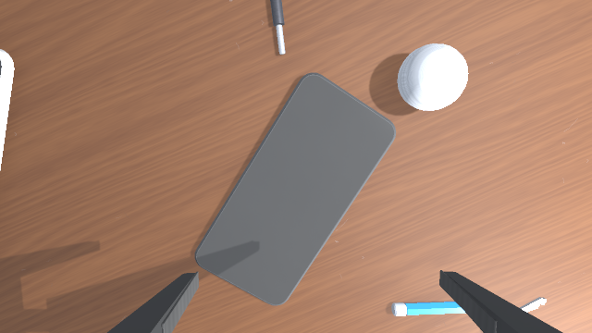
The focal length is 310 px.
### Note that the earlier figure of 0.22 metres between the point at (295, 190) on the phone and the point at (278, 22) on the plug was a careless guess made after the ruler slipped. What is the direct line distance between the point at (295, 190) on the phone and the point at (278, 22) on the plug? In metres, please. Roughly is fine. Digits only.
0.11

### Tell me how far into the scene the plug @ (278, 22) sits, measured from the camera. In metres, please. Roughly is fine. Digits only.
0.19

